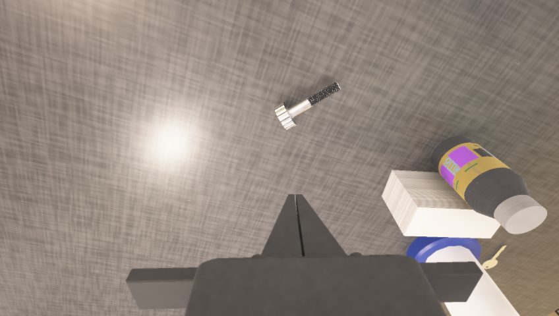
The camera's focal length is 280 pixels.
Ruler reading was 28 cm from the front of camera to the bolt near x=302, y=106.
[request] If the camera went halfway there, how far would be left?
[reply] 14 cm
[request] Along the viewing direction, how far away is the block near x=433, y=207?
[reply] 29.8 cm
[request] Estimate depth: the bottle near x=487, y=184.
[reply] 26.8 cm
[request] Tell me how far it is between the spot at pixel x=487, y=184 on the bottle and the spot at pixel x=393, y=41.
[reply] 16.7 cm
